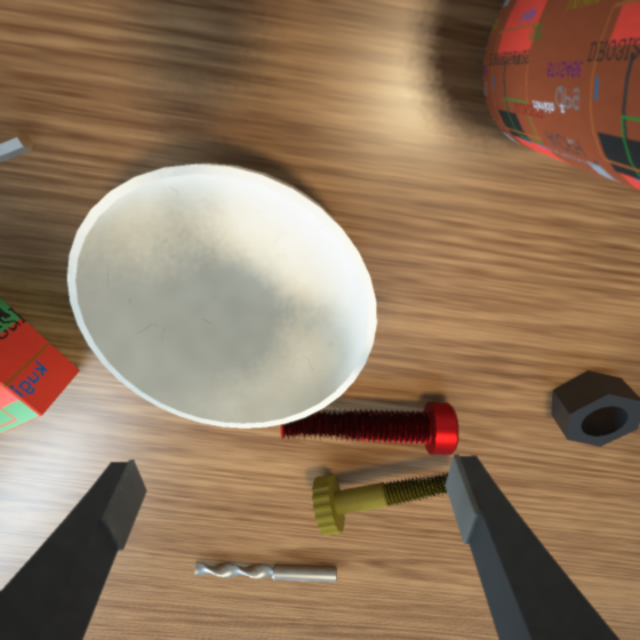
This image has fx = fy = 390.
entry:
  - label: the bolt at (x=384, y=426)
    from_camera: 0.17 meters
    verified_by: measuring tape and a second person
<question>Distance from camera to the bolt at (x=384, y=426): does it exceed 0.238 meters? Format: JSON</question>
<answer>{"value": false}</answer>
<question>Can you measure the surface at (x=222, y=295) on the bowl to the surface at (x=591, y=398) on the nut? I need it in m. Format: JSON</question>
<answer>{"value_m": 0.158}</answer>
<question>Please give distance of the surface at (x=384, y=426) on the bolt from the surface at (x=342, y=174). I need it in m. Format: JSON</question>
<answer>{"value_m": 0.106}</answer>
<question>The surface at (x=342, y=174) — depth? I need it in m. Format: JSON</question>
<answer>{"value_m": 0.128}</answer>
